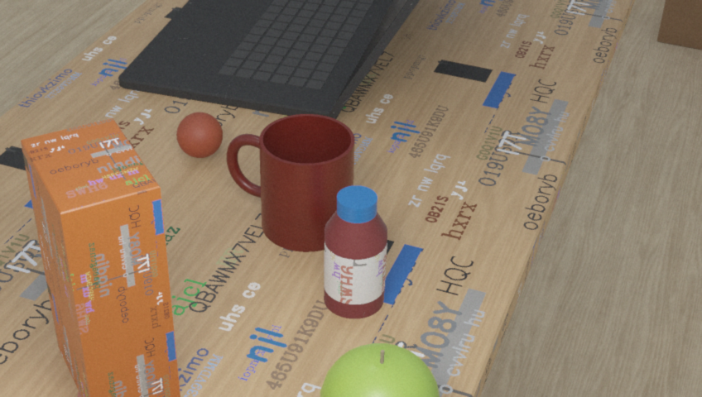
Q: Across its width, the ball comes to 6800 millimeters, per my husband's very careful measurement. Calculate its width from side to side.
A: That 6800 millimeters doesn't fit this picture. I'd estimate 41 millimeters.
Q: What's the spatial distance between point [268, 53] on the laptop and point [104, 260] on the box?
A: My estimate is 533 millimeters.
